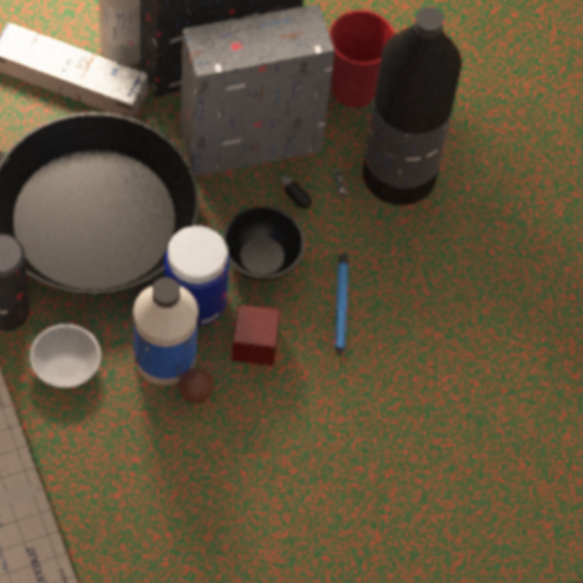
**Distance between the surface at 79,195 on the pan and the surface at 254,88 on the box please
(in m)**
About 0.26 m.

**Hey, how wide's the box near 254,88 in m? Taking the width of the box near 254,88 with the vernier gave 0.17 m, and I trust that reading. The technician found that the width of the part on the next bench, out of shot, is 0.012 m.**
0.17 m wide.

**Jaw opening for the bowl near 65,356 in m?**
0.07 m

